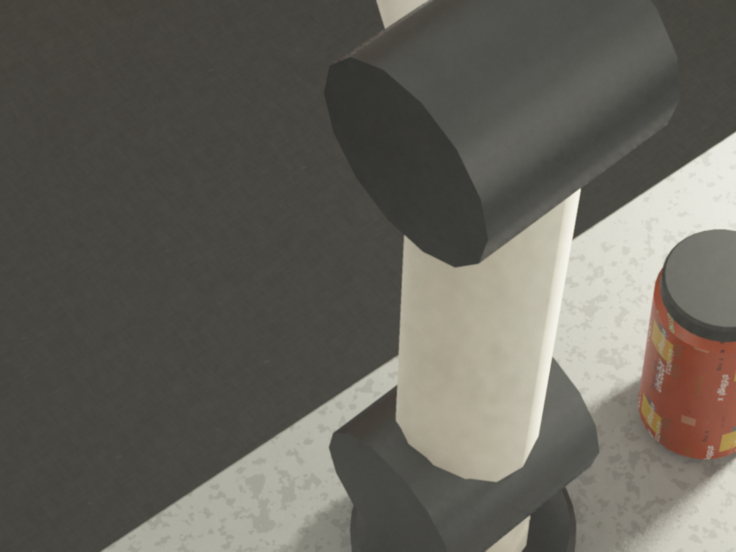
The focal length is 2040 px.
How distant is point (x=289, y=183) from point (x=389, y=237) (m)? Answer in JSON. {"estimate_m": 0.149}
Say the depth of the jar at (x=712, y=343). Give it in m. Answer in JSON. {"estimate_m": 1.185}
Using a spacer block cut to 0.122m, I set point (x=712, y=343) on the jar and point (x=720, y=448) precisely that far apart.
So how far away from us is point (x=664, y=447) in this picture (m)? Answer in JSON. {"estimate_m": 1.369}
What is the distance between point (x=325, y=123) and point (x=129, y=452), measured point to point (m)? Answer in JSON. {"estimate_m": 0.544}
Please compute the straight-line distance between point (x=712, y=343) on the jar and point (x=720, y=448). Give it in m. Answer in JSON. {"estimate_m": 0.122}
